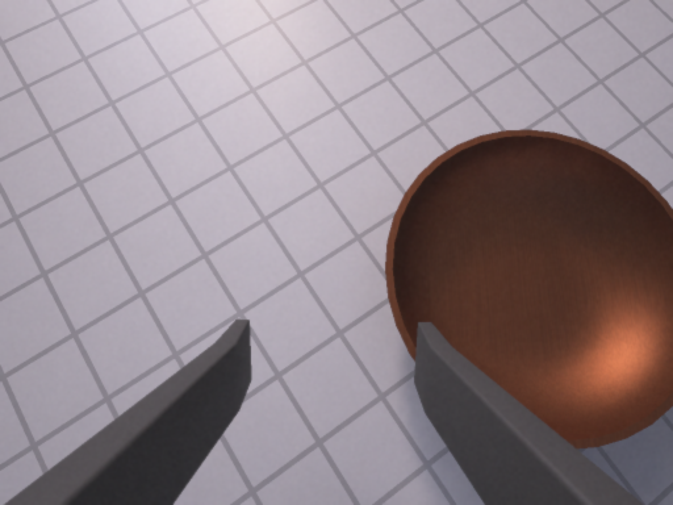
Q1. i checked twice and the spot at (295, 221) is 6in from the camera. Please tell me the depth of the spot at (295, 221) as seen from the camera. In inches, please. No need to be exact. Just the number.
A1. 6

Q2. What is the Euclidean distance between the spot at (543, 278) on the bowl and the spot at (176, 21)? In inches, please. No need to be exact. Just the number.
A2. 7

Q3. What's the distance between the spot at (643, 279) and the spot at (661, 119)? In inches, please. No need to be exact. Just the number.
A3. 3

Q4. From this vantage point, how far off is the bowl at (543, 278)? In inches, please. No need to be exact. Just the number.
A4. 6

